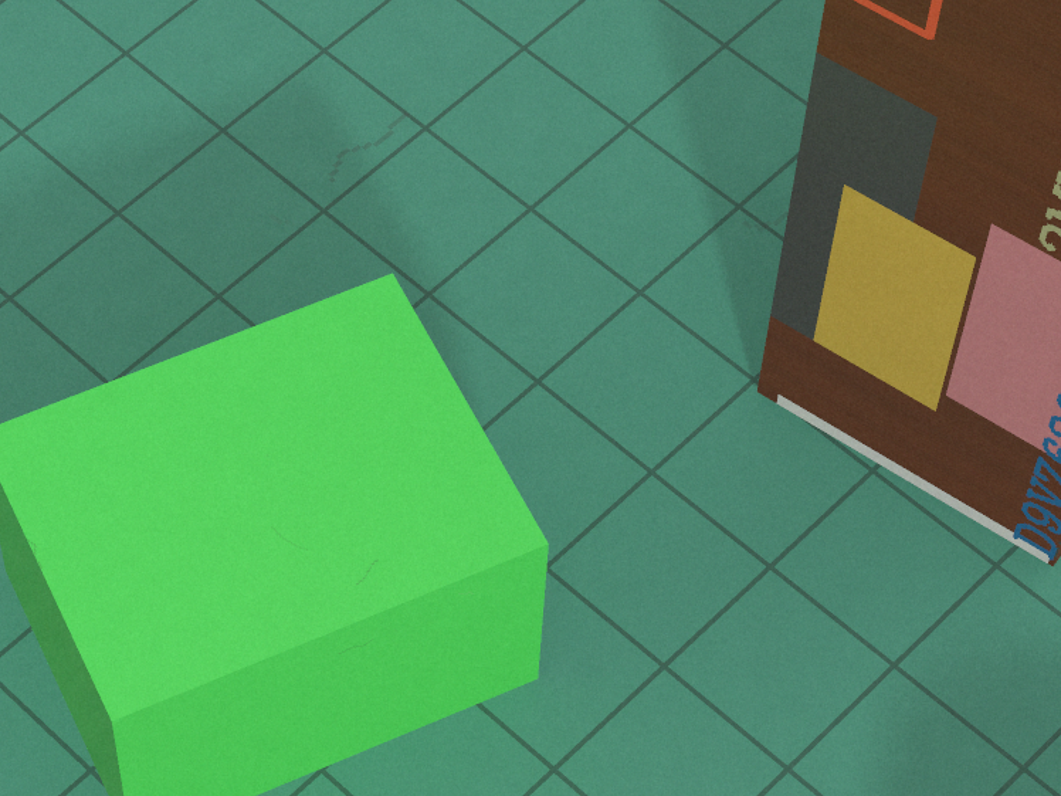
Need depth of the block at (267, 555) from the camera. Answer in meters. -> 0.293 meters
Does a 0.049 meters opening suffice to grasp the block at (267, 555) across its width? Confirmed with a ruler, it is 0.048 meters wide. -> yes
